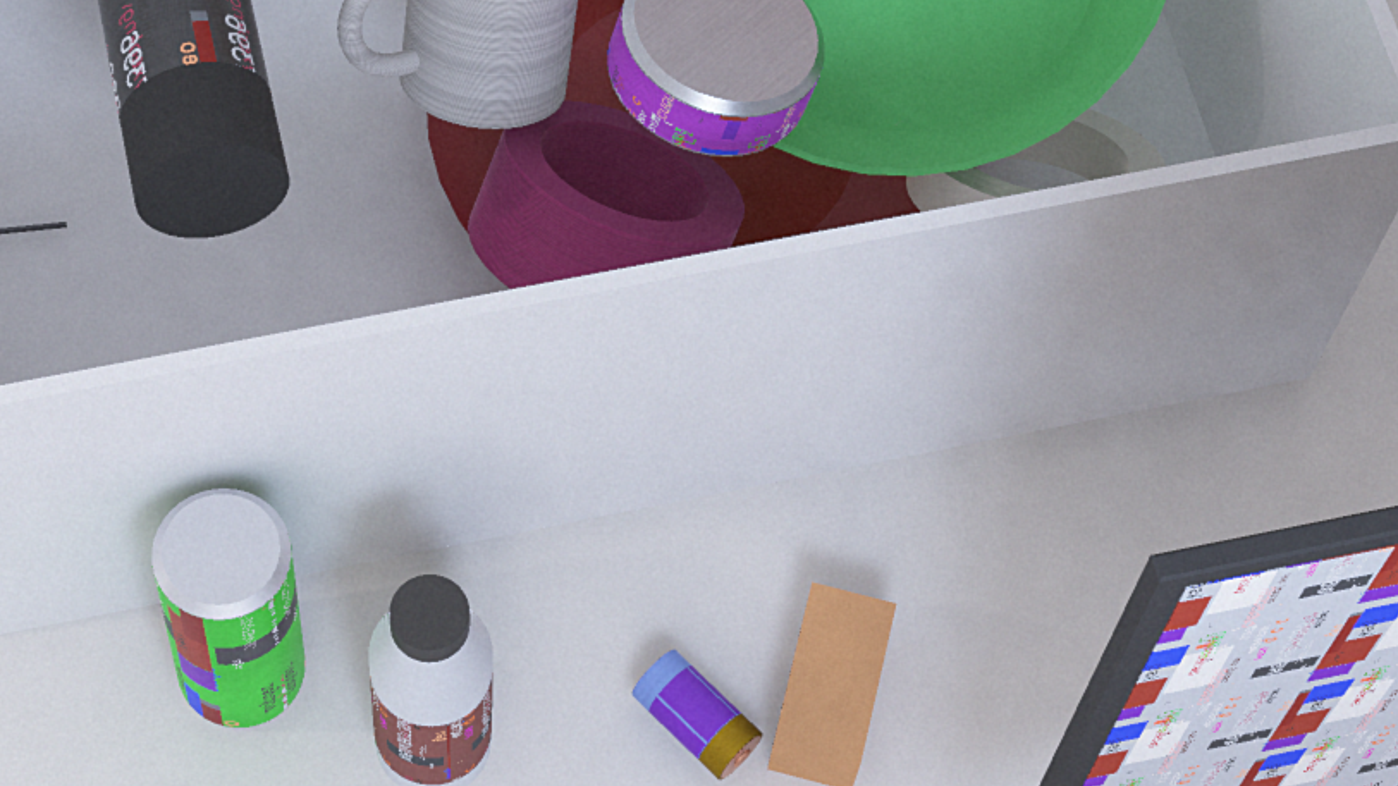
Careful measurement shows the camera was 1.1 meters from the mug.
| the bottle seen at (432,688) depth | 1.02 meters |
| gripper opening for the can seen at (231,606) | 0.04 meters |
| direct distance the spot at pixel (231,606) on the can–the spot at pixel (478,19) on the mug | 0.21 meters |
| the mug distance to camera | 1.1 meters |
